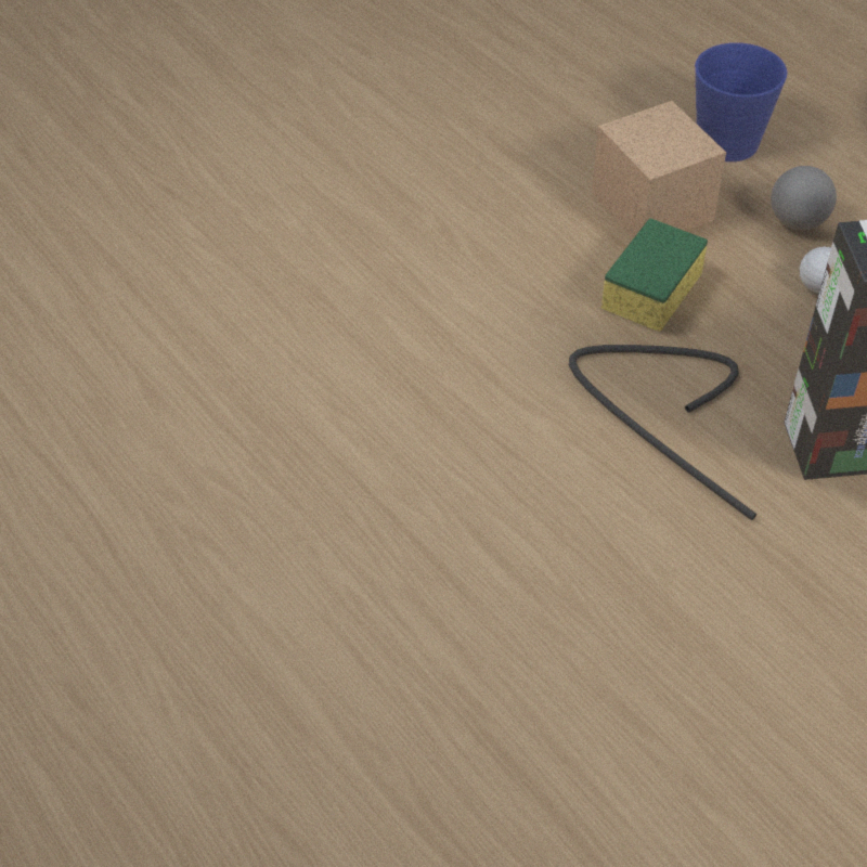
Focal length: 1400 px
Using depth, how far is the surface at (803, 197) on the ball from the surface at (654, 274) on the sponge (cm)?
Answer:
Approx. 16.5 cm.
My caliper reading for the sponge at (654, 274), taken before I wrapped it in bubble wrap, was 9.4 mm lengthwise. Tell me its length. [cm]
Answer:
Roughly 9.4 cm. The 9.4 mm figure must have the wrong number or unit.
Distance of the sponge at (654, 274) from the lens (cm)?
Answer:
Approx. 117.1 cm.
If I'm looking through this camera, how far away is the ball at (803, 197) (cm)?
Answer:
Approx. 122.2 cm.
